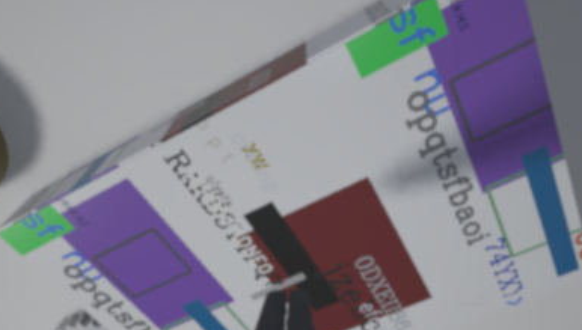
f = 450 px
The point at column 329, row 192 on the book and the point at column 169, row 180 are 5.8 centimetres apart.
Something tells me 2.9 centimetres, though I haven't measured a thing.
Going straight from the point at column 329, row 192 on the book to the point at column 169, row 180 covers 5.8 centimetres.
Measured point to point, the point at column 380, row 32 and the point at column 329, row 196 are 6 centimetres apart.
